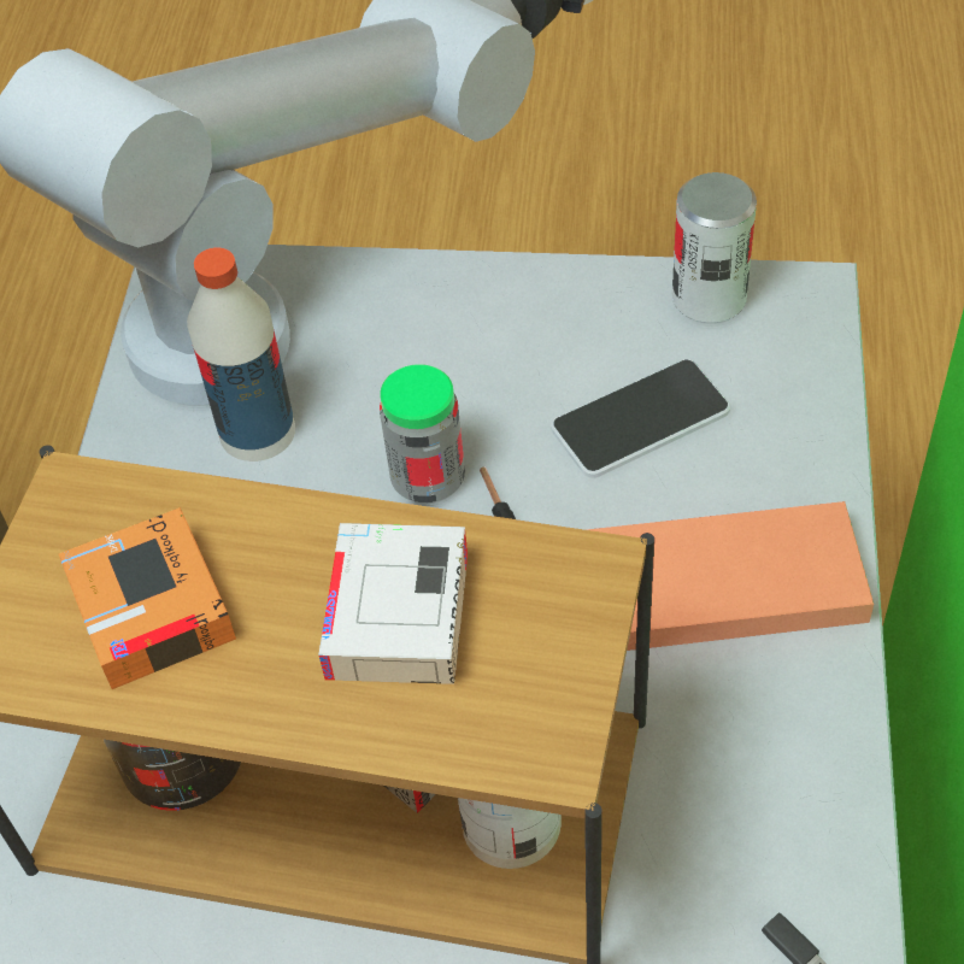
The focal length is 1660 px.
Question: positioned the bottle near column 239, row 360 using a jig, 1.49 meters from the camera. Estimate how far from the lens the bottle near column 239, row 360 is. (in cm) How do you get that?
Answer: Depth = 149.0 cm (given)
No estimate is needed, so the answer is 149.0 cm.
